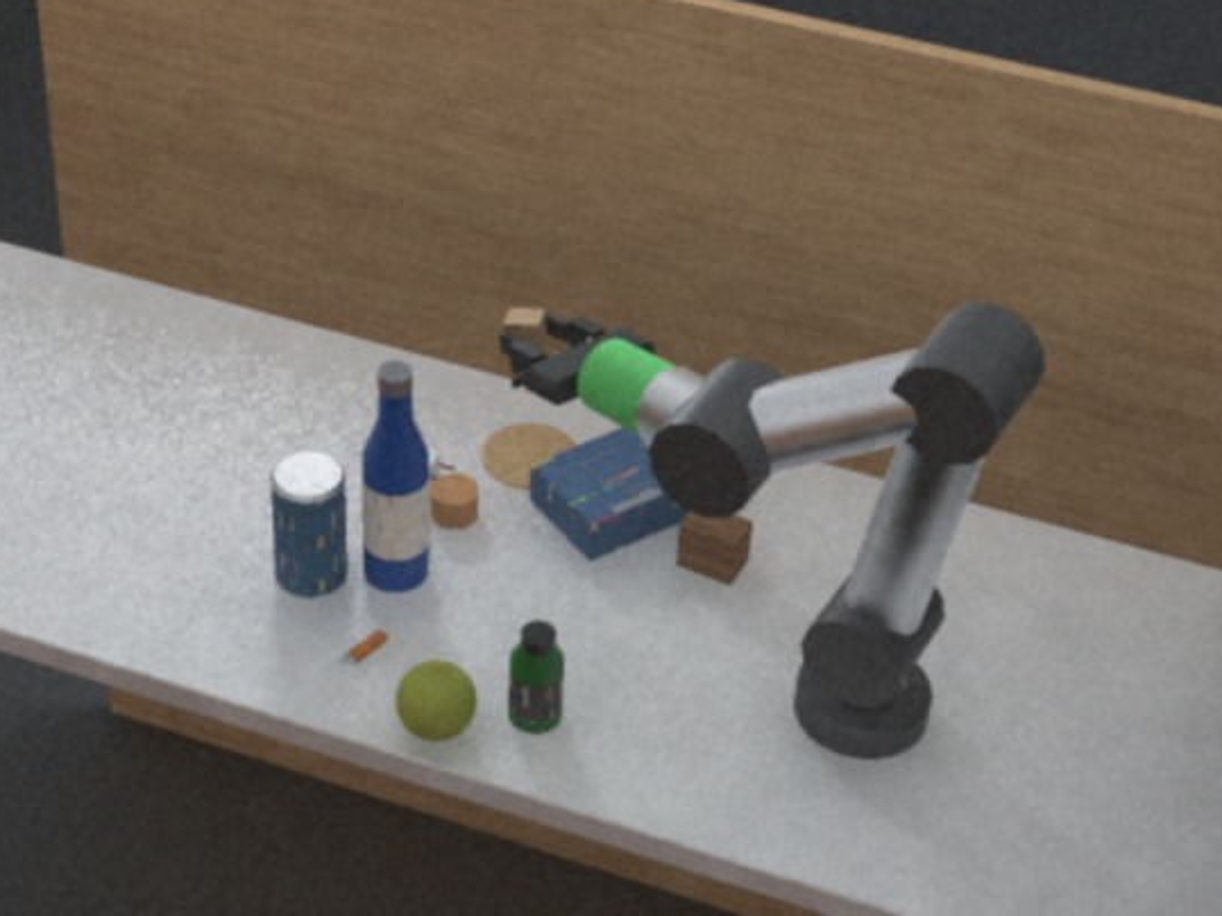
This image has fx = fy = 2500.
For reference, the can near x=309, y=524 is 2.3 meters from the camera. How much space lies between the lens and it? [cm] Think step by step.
Depth: about 230.0 cm (given)
There's nothing to calculate: the depth is 230.0 cm.
